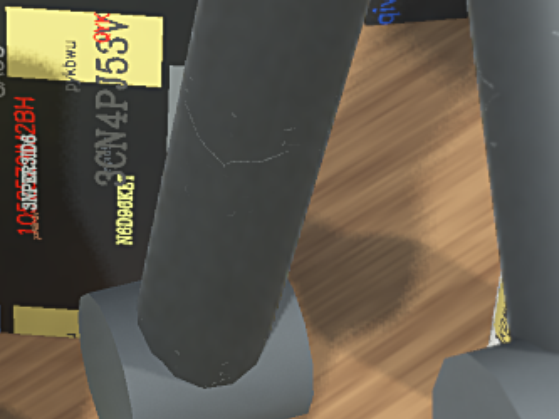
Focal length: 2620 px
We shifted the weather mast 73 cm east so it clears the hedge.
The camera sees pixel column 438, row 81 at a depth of 113 cm.
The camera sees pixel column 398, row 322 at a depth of 103 cm.
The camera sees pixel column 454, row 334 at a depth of 102 cm.
